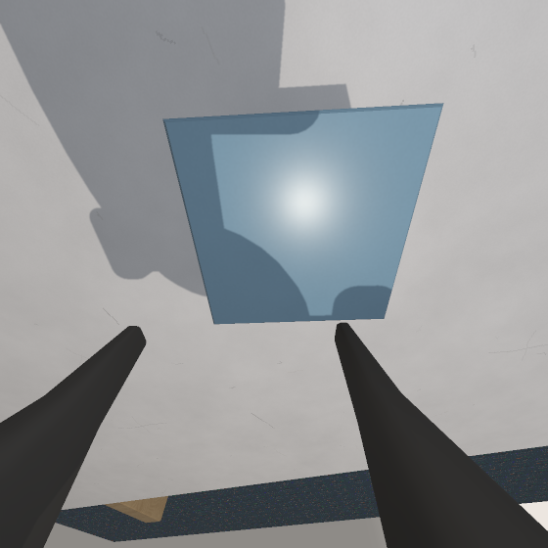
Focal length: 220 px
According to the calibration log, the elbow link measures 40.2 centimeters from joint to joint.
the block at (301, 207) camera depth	6 centimeters
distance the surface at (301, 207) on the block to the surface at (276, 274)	2.2 centimeters
